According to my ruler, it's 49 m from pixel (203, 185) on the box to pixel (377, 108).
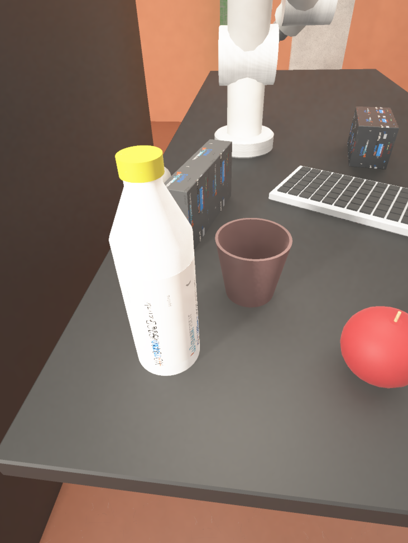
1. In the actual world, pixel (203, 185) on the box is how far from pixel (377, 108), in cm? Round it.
Roughly 49 cm. The 49 m figure must have the wrong number or unit.
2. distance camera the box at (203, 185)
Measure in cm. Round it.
about 45 cm
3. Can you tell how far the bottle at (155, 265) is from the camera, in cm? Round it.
about 24 cm
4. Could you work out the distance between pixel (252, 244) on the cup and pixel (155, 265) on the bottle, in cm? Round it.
about 19 cm
